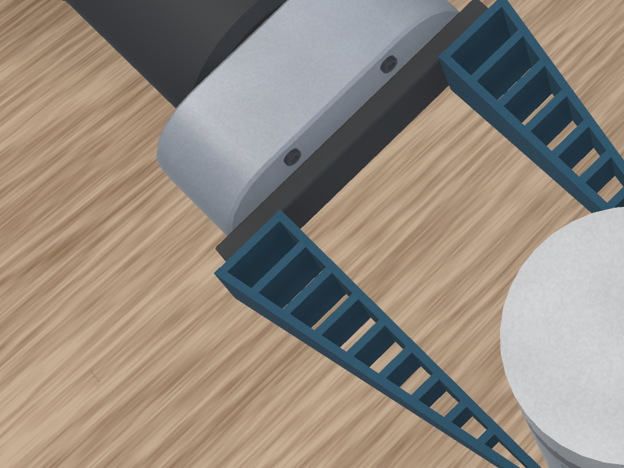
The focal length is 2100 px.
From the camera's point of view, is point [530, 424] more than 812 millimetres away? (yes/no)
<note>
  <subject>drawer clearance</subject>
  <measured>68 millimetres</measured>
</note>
No
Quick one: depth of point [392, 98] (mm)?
537 millimetres
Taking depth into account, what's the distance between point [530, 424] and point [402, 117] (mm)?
123 millimetres
